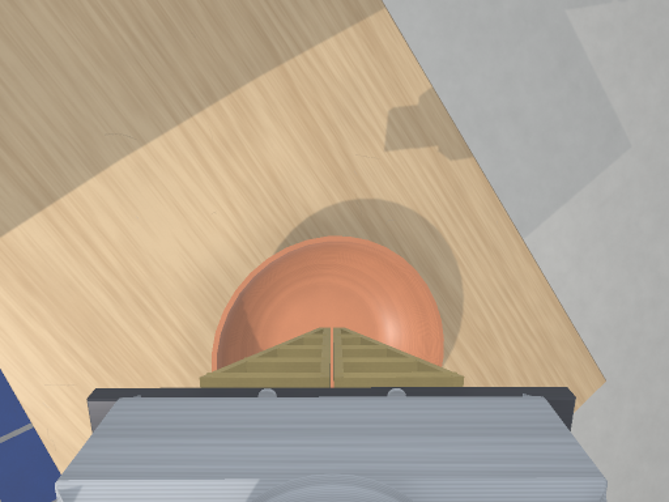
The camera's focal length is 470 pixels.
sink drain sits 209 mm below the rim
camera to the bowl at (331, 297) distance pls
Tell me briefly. Close to 322 mm.
